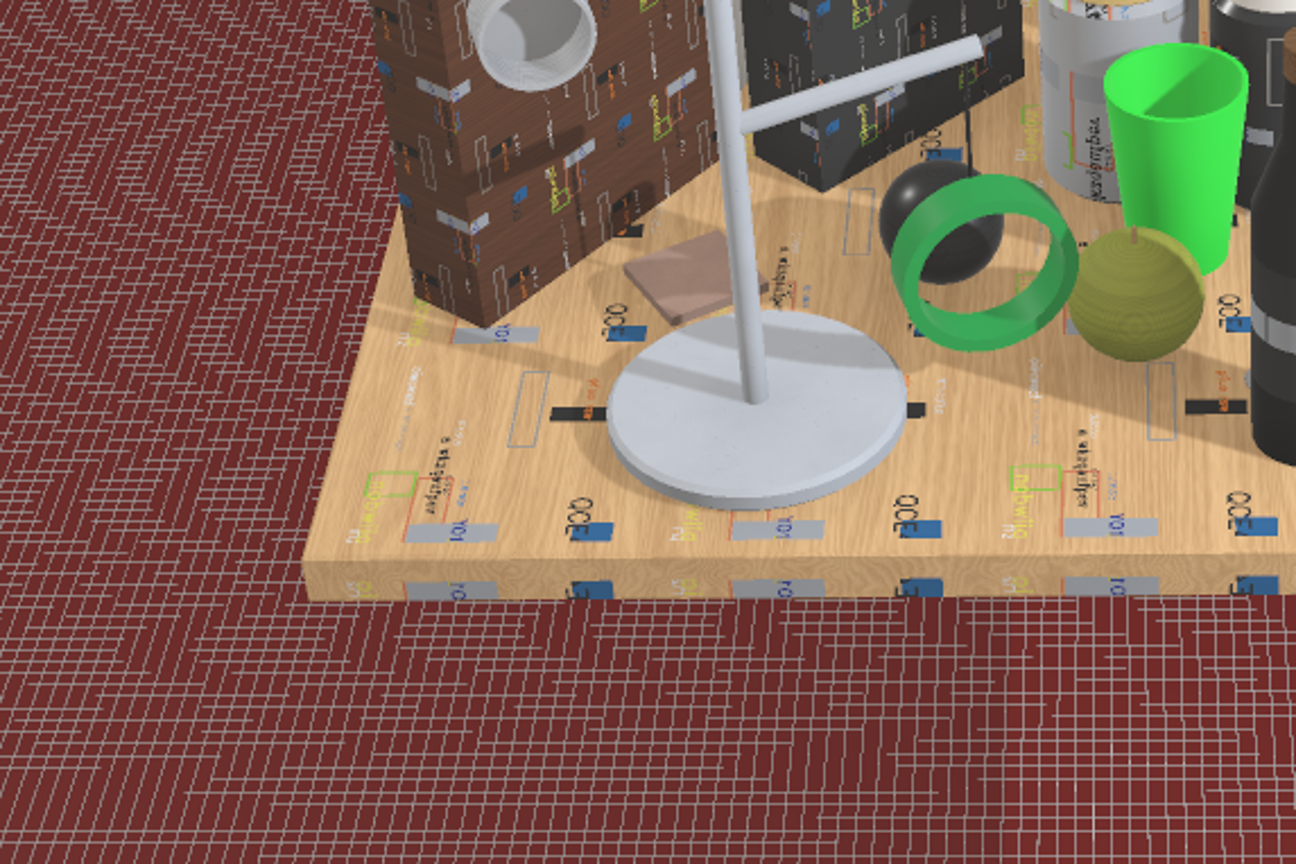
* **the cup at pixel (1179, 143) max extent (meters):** 0.1
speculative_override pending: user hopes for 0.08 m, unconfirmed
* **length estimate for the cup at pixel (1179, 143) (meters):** 0.1
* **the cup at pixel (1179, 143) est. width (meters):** 0.06
